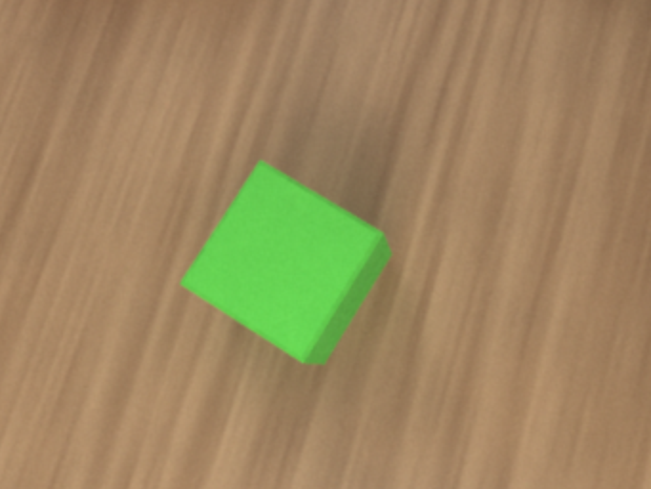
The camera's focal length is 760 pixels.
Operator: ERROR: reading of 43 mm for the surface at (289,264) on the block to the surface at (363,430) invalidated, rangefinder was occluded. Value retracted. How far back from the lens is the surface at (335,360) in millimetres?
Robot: Approximately 213 mm
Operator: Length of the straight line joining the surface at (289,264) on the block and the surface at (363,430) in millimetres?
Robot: Approximately 57 mm
